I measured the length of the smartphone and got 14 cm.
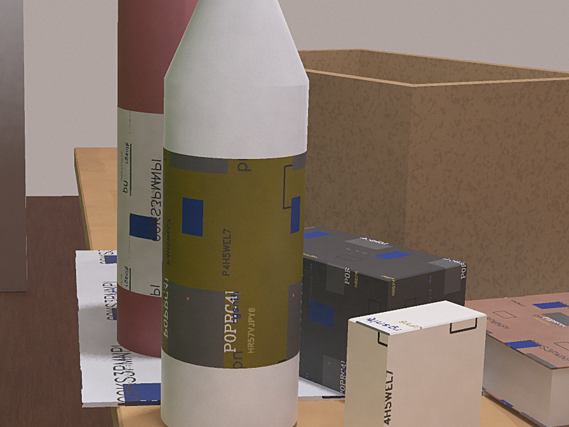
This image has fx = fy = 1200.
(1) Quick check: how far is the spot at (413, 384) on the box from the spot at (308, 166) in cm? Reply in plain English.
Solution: About 30.5 cm apart.
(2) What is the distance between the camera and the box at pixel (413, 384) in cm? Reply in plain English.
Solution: 60.7 cm from the camera.
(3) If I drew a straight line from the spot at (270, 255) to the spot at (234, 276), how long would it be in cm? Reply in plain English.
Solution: I'd say 2.2 cm.
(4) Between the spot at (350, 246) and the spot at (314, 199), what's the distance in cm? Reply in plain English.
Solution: They're about 14.1 cm apart.
